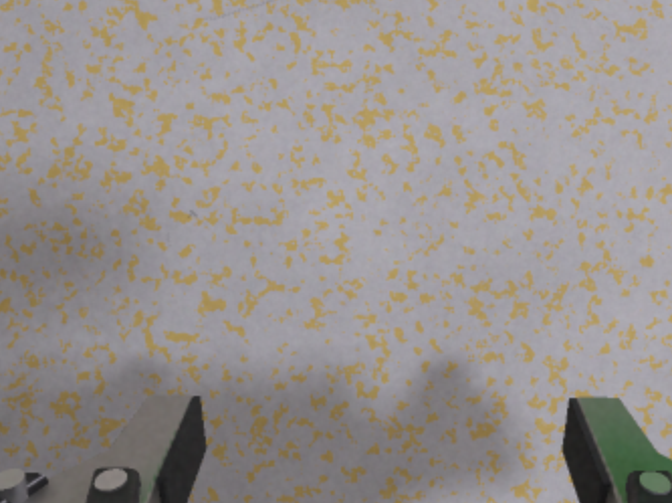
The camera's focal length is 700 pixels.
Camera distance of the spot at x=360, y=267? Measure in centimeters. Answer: Approx. 18.3 centimeters
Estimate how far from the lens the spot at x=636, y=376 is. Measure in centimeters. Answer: Approx. 18 centimeters
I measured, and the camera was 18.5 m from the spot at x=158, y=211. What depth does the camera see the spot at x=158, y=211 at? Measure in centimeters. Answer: About 18.5 centimeters, going by the photo. Is 18.5 m a typo?
